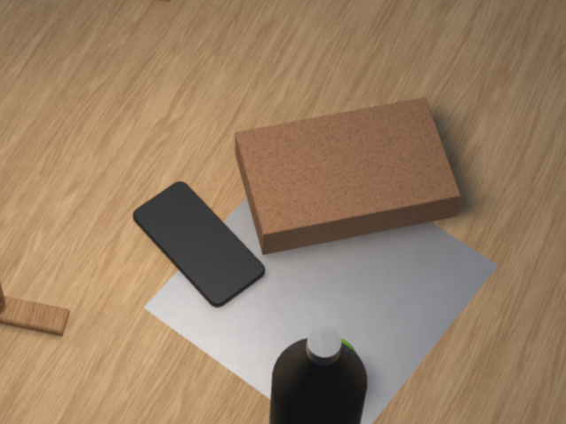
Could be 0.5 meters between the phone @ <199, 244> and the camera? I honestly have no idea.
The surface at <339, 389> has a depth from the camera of 1.4 meters.
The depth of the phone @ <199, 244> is 1.7 meters.
